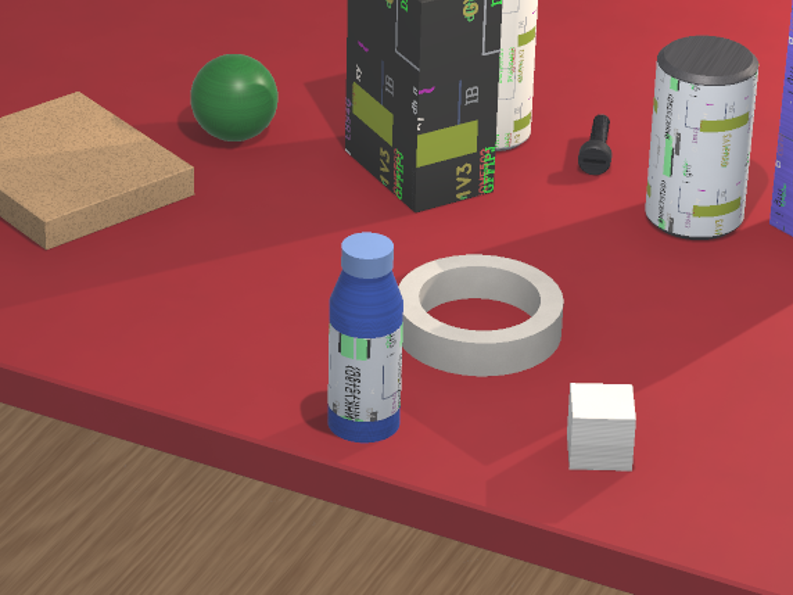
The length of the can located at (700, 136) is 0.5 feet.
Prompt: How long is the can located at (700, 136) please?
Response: The overall length of the can located at (700, 136) works out to 0.5 feet.

